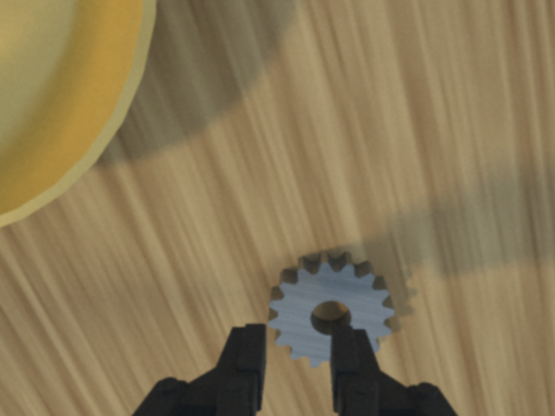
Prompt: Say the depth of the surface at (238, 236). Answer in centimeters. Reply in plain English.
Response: About 18 centimetres.

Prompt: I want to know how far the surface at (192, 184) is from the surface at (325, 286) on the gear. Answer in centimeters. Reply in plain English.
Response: About 5.6 centimetres apart.

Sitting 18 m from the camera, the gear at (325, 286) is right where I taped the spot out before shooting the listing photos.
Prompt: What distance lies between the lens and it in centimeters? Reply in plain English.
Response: Roughly 17.5 centimetres. The 18 m figure must have the wrong number or unit.

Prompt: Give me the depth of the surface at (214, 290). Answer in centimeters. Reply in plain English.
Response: Estimated at 18.8 centimetres.

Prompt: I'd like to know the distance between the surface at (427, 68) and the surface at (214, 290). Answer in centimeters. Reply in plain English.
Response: roughly 10.4 centimetres

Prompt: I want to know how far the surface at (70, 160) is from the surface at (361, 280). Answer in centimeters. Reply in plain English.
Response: Somewhere around 9.6 centimetres.

